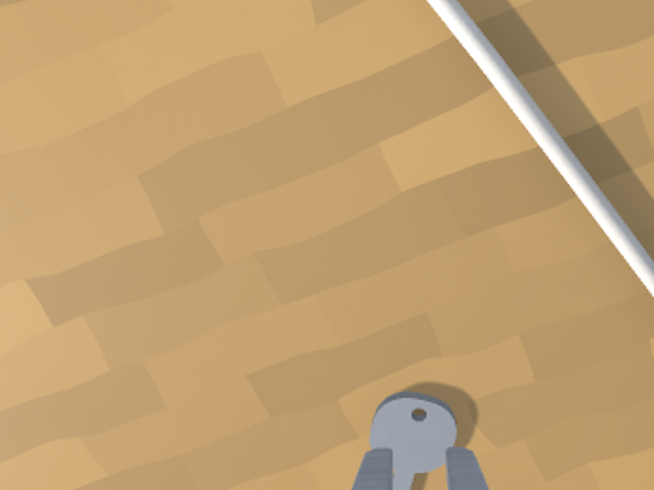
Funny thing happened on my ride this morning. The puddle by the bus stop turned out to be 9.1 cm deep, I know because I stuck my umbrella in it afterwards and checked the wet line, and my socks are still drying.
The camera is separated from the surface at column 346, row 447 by 19.2 cm.
